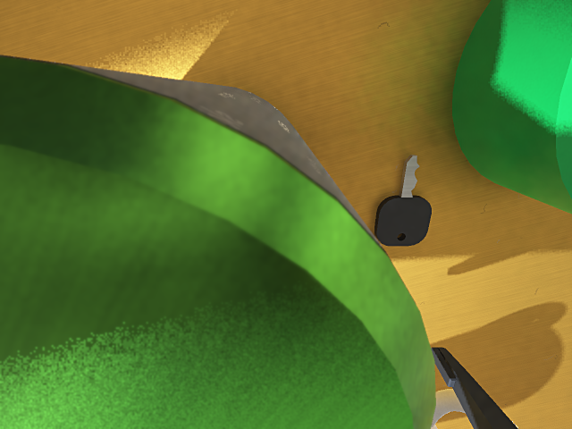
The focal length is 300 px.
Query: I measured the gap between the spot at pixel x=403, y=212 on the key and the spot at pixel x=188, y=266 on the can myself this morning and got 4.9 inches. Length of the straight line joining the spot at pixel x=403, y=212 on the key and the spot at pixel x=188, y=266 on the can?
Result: 4.9 inches
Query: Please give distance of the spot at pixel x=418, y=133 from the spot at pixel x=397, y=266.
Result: Straight line: 2.5 inches.
